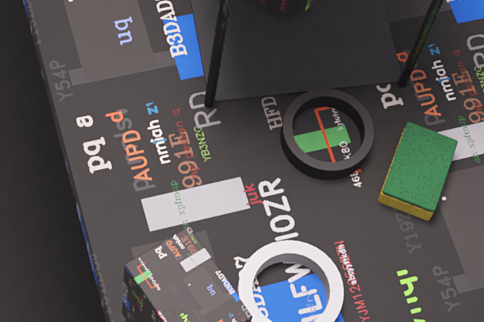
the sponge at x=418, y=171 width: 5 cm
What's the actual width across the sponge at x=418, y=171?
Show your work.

Real span = 5.0 cm (given)
There's nothing to calculate: the width is 5.0 cm.
